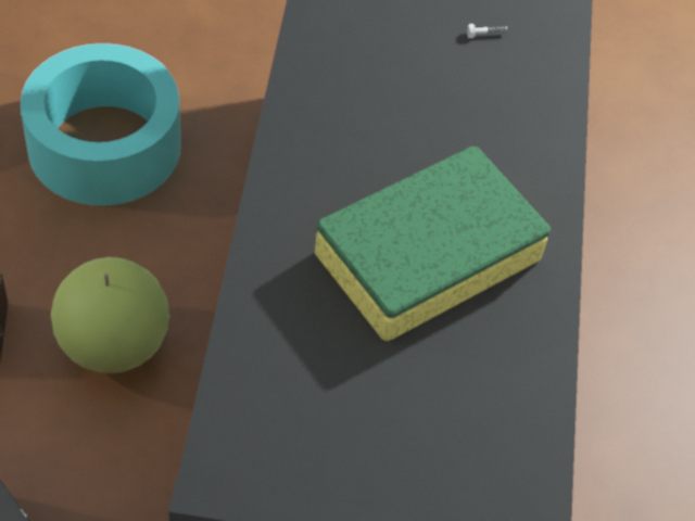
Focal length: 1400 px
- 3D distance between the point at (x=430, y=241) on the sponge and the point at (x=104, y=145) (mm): 358
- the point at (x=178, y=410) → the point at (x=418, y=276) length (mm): 292
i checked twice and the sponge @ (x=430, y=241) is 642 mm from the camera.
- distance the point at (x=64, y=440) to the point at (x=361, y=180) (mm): 284
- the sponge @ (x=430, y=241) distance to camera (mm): 642
